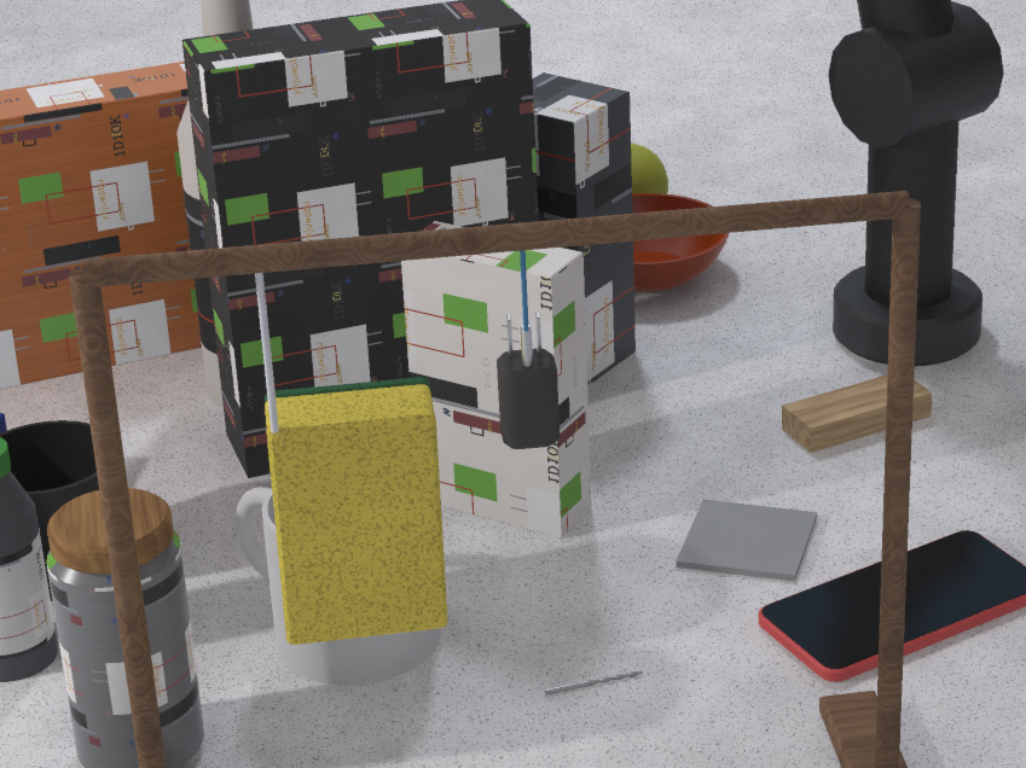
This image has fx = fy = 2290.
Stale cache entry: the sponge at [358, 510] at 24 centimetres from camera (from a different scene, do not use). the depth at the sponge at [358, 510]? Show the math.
Real size ≈ 7.2 cm
Endpoints: (274, 518), (440, 503)
Size in the image = √((440 − 274)² + (518 − 503)²) = 167 px
Depth = focal length × real size / size in the image = 2290 × 7.2 / 167 = 98.7 cm
